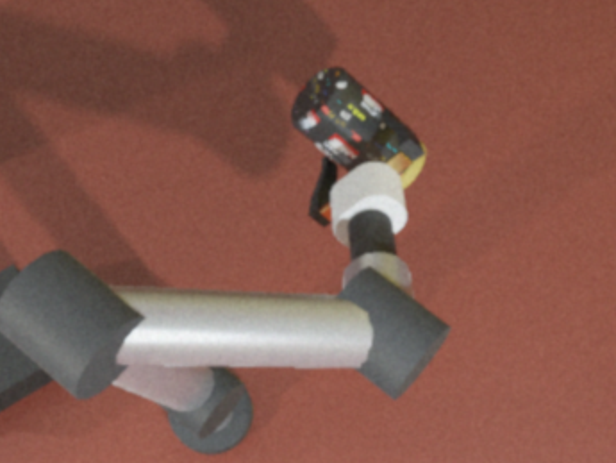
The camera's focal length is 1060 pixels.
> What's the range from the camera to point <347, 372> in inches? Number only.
54.6
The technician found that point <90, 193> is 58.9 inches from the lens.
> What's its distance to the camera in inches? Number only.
58.9
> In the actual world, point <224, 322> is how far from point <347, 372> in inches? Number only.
22.2
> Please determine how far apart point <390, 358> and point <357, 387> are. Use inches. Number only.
19.5
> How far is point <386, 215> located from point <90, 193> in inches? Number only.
23.8
